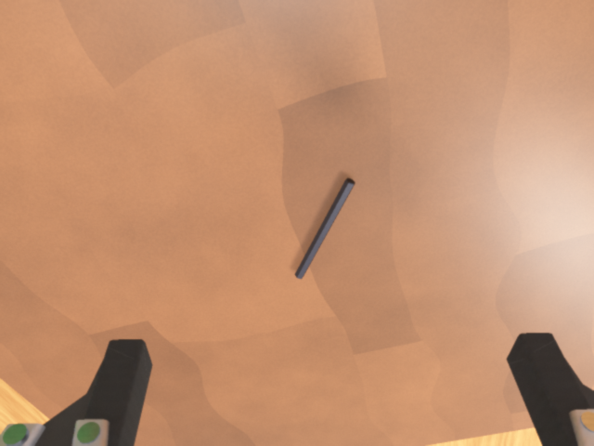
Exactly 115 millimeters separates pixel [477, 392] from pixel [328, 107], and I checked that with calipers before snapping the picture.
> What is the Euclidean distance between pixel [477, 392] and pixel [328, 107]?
115 millimeters
